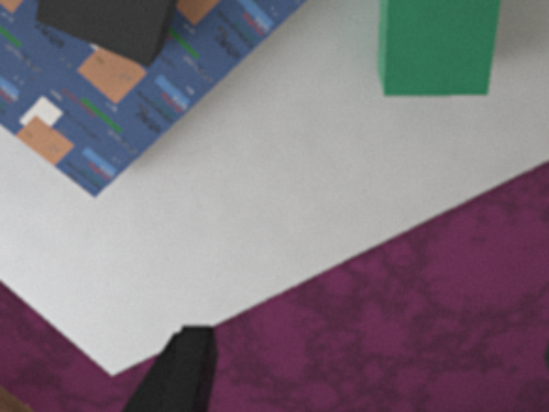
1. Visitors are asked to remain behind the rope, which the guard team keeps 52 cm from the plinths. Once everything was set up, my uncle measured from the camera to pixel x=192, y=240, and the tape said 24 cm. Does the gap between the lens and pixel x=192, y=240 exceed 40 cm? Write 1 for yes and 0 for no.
0
